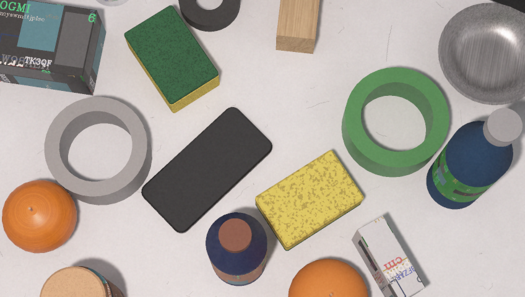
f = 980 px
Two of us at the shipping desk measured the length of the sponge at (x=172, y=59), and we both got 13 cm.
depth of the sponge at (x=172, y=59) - 135 cm
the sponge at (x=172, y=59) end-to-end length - 13 cm
